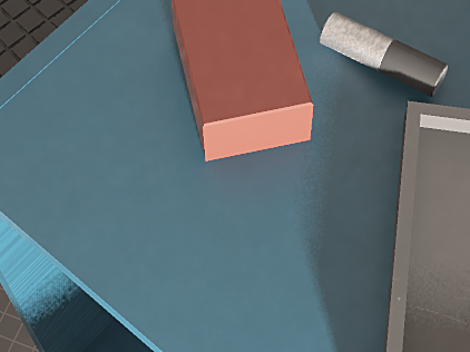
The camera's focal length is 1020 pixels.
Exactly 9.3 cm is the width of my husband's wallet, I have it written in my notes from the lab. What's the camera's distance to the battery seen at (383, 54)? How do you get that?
Real span: about 1.4 cm
Edges: (375, 68), (390, 37)
Span in pixels = sqrt((390 - 375)^2 + (68 - 37)^2) = 34 px
Depth = focal length * real span / span in pixels = 1020 * 1.4 / 34 = 42.0 cm
